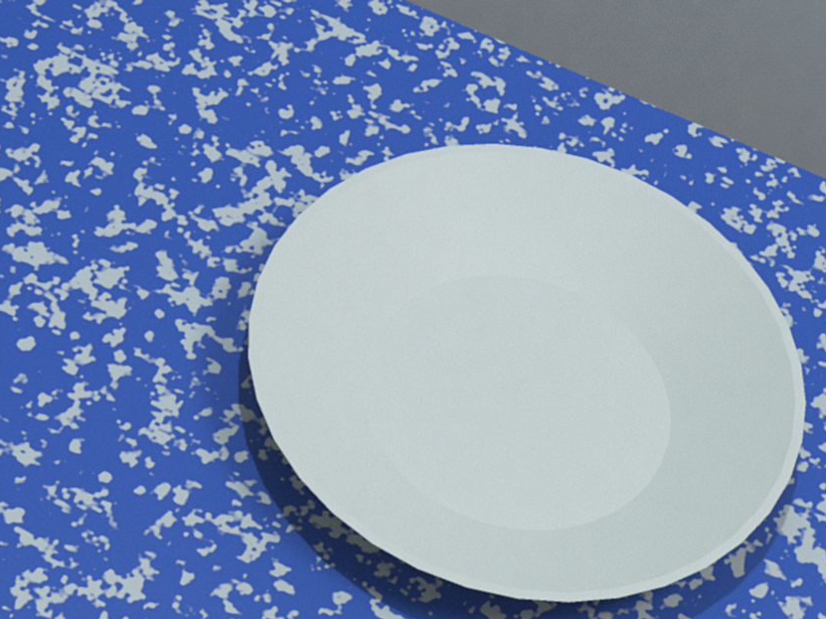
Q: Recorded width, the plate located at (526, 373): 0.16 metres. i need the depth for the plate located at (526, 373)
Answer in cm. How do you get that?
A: Real size = 16.0 cm (from the question)
Edge pixels: (250, 310), (801, 435)
Size in pixels = √((801 − 250)² + (435 − 310)²) = 565 px
Focal length ≈ 3140 px
Depth = focal length × real size ÷ size in pixels = 3140 × 16.0 ÷ 565 = 88.9 cm
